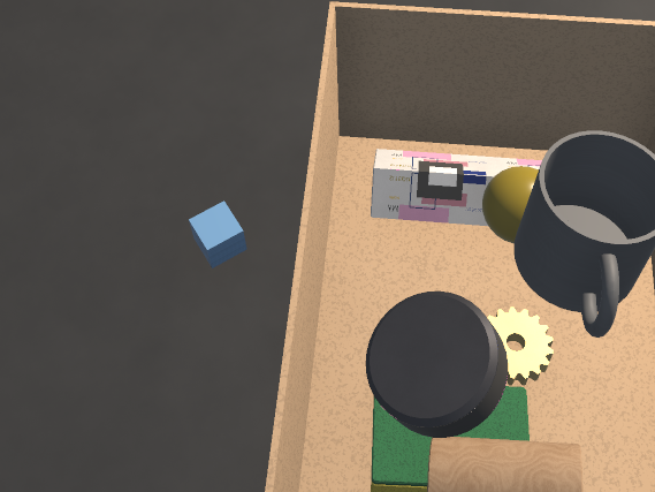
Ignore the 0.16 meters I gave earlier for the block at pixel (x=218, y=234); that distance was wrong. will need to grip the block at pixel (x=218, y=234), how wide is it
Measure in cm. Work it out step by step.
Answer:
Distance from the camera ≈ 77.2 cm
Endpoints: (198, 245), (237, 223)
Size in the image = √((237 - 198)² + (245 - 223)²) = 45 px
Focal length ≈ 1010 px
Physical size = distance from the camera · size in the image / focal length = 77.2 · 45 / 1010 = 3.4 cm
